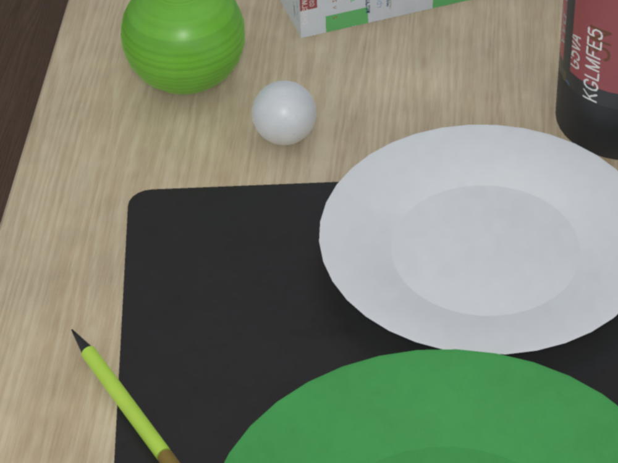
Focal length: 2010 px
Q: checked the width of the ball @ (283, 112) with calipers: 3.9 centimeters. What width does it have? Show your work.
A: True span: about 3.9 cm, as given
So the width is 3.9 cm.
